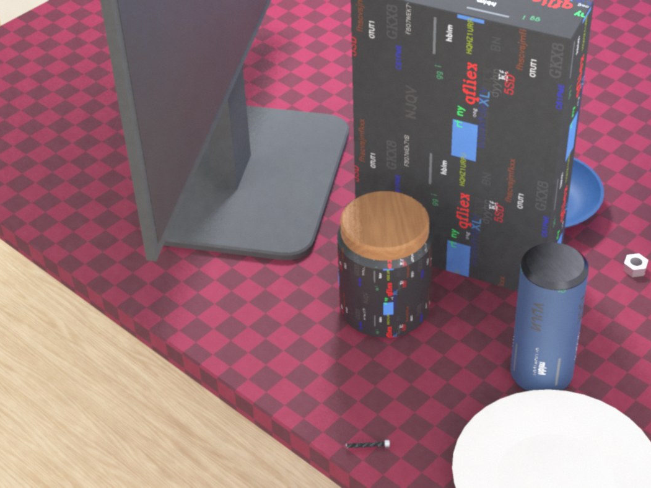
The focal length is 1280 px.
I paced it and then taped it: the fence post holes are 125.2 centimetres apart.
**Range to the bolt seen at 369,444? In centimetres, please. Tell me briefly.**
About 103.8cm from the camera.

